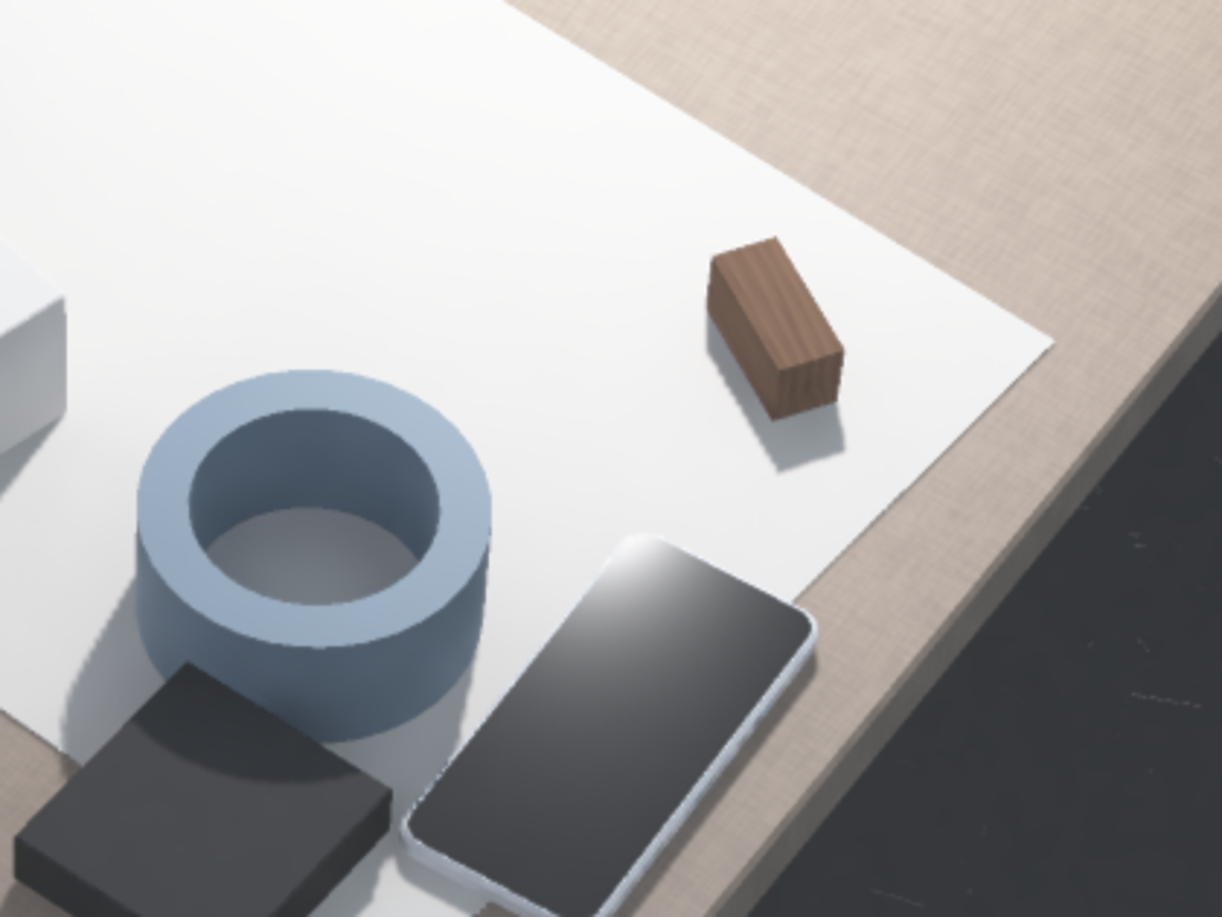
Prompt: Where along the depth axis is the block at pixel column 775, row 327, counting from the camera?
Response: 1.95 m

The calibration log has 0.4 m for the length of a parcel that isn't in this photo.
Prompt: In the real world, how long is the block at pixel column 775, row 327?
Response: 0.06 m

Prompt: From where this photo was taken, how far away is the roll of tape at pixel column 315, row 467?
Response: 1.92 m

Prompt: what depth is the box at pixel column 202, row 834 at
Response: 1.84 m

